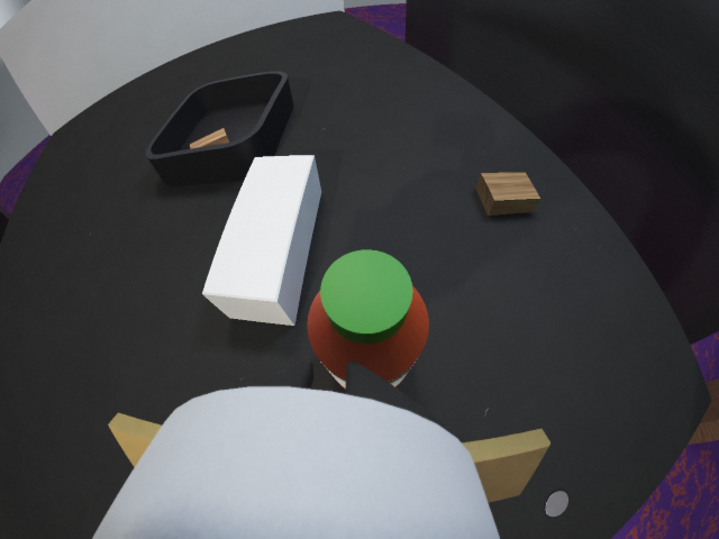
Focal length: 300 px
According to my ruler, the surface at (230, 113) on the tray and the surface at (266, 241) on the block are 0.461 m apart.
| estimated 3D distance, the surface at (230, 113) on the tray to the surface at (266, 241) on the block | 0.461 m. |
